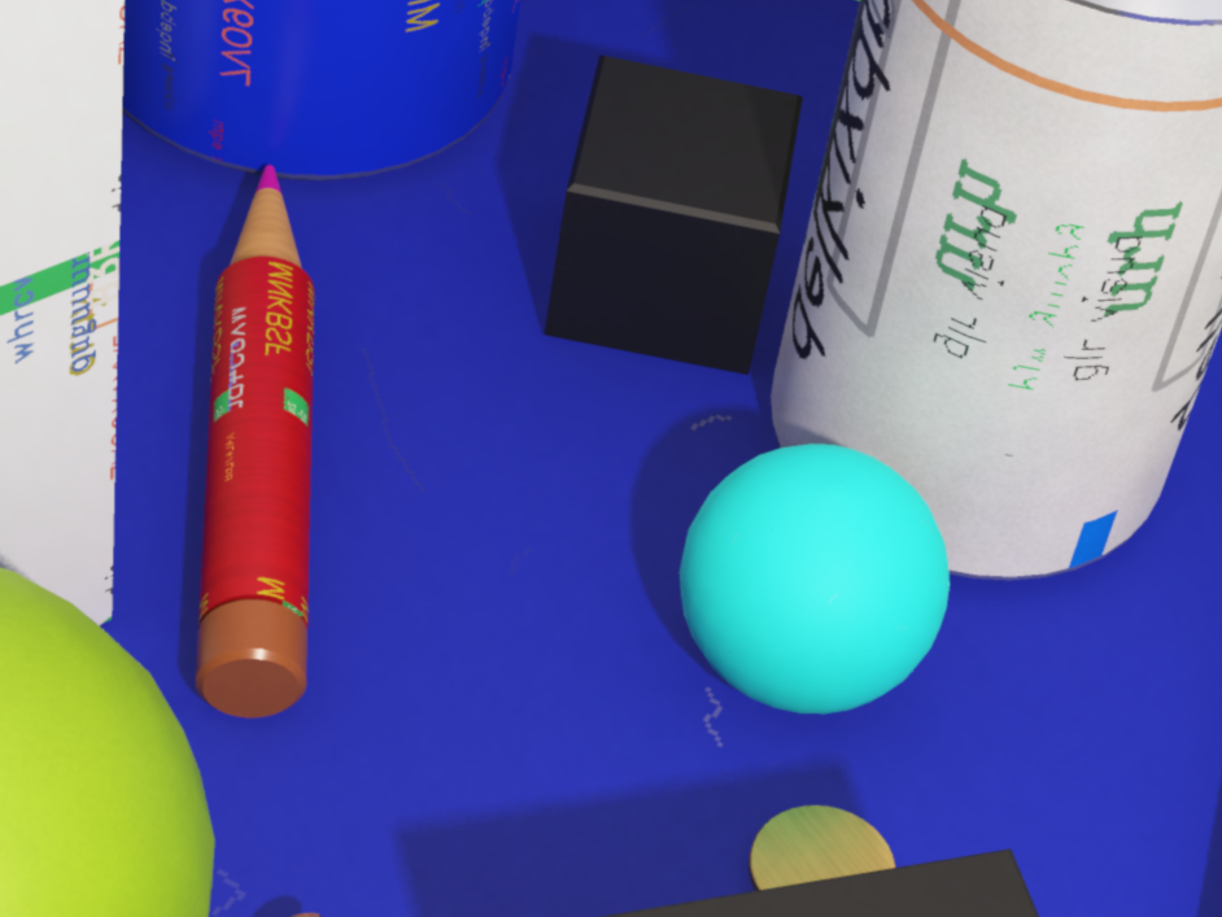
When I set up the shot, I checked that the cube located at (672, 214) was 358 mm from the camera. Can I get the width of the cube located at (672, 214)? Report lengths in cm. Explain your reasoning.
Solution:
Distance = 35.8 cm (from the question)
Endpoints: (565, 193), (779, 236)
Size in pixels = √((779 - 565)² + (236 - 193)²) = 218 px
Focal length ≈ 3180 px
Real size = distance × size in pixels / focal length = 35.8 × 218 / 3180 = 2.5 cm
